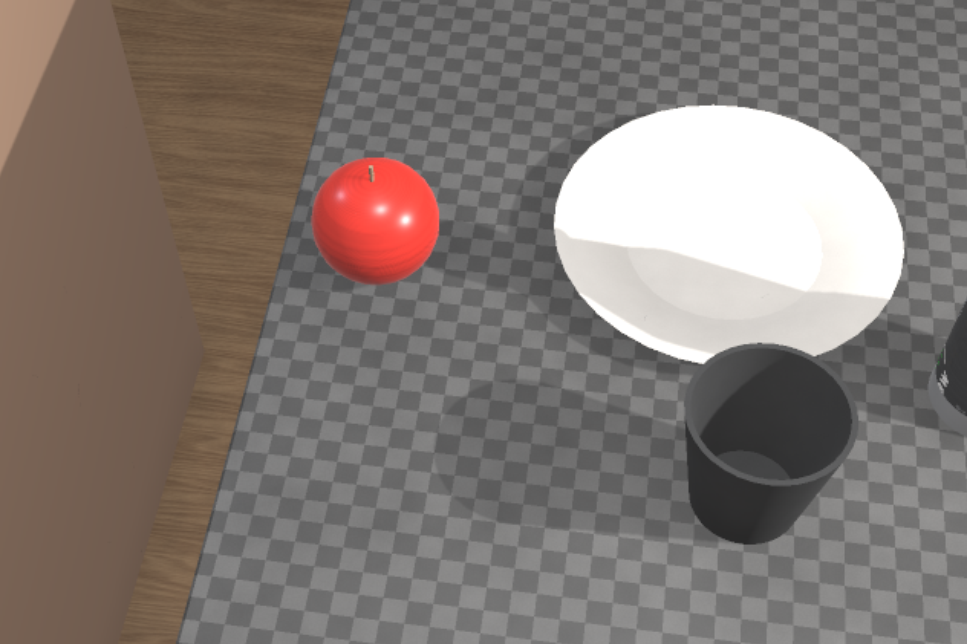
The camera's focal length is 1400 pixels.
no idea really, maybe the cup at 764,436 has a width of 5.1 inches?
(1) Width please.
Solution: 3.1 inches.
